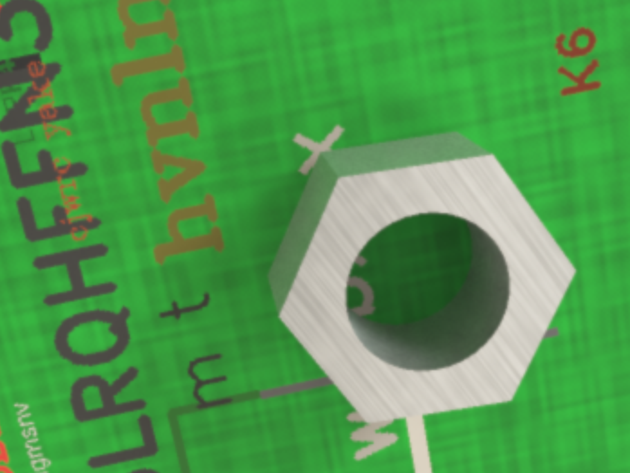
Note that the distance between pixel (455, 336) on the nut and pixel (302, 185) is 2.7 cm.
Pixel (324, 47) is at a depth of 12.8 cm.
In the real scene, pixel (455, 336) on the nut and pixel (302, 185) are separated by 2.7 cm, point to point.
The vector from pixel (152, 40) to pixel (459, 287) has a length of 5.1 cm.
